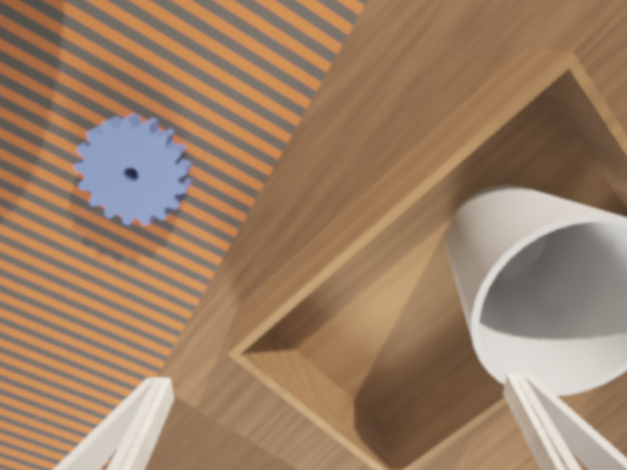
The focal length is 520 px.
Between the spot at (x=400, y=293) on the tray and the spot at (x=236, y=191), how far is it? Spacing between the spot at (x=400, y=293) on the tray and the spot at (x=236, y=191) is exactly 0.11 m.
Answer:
0.11 m
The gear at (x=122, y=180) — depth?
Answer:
0.256 m
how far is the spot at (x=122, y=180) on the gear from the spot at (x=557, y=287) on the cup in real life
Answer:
0.228 m
